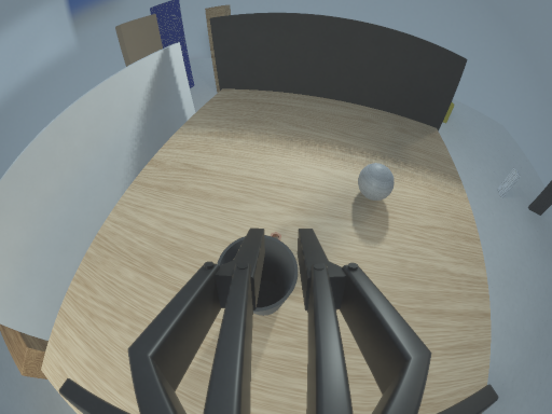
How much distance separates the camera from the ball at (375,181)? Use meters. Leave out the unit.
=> 0.321
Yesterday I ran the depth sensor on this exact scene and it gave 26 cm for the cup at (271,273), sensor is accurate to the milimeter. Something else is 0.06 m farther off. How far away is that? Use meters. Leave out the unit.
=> 0.32
